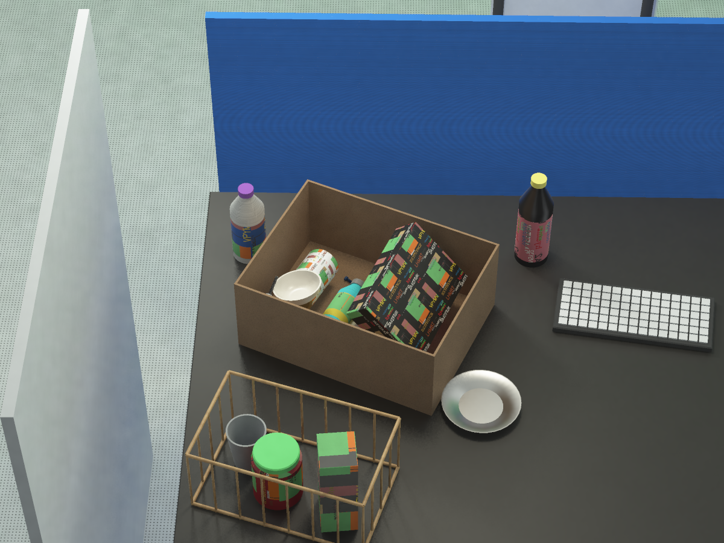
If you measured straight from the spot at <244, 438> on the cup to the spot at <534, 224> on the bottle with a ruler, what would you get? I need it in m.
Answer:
~0.71 m
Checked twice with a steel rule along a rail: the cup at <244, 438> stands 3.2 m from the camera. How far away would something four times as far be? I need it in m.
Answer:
12.8 m
